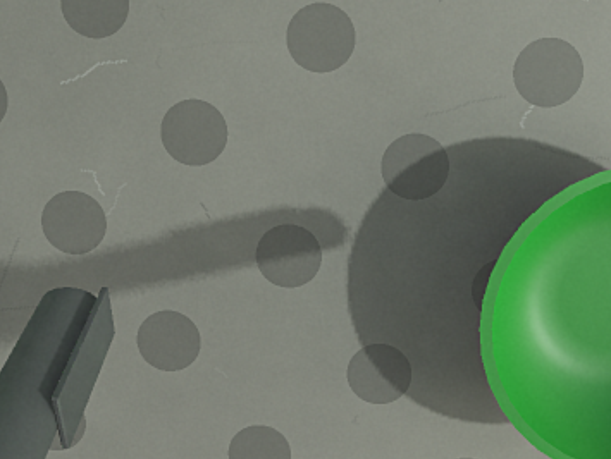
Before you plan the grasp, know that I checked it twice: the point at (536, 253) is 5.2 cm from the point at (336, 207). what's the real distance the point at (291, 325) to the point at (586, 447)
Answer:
~7.9 cm
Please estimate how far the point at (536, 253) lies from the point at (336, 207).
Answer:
5.2 cm
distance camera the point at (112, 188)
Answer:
~18.9 cm
